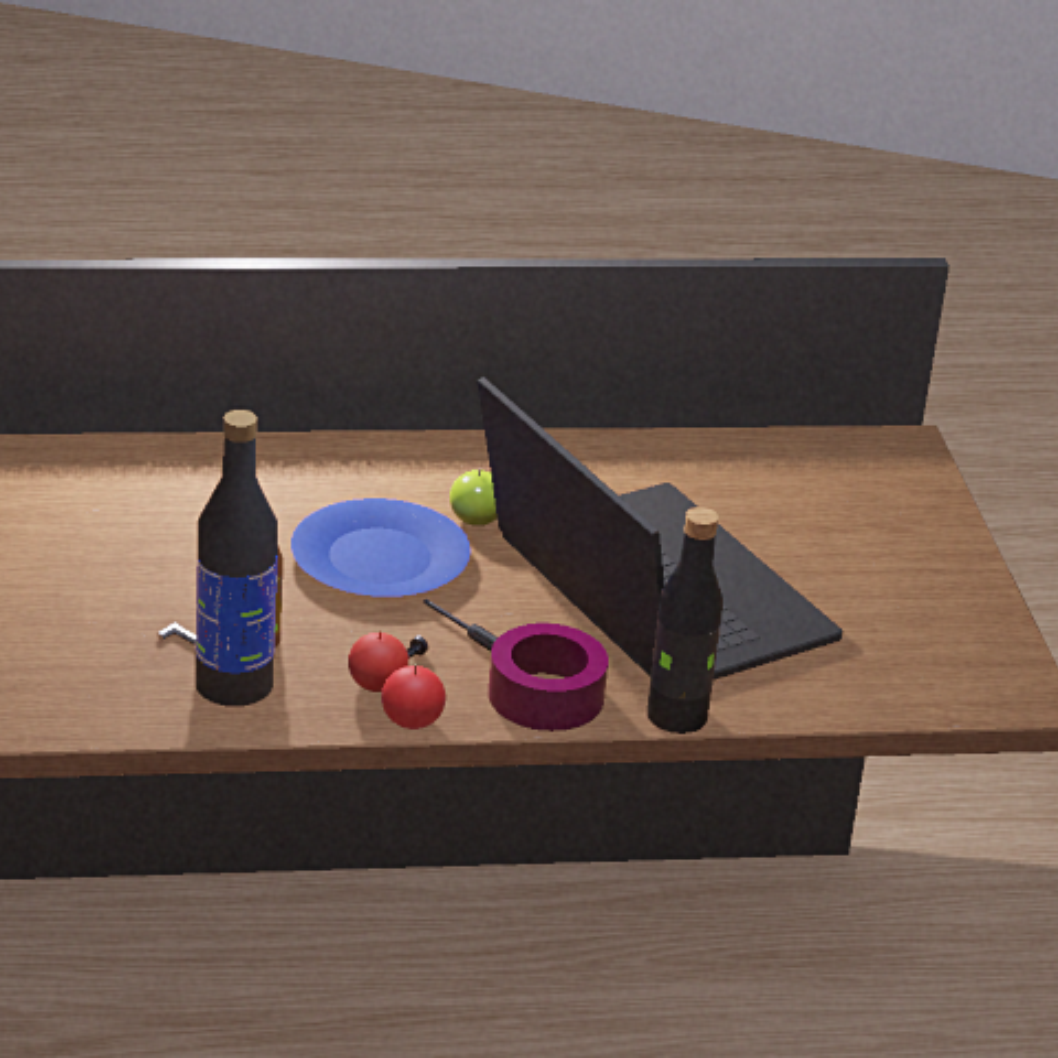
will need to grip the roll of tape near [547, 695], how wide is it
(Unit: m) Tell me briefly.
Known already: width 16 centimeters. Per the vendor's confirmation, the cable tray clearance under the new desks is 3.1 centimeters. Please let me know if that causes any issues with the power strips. The span of the roll of tape near [547, 695] from edge to edge is 0.16 m.
